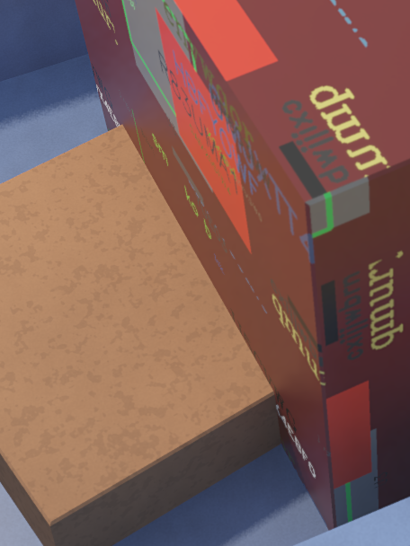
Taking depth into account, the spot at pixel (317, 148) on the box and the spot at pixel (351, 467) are 4.9 in apart.
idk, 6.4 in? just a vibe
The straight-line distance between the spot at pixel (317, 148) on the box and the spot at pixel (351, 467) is 4.9 in.
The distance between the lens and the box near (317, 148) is 12.3 in.
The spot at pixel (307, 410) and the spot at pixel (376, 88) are 4.3 in apart.
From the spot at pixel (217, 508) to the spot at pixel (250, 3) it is 6.9 in.
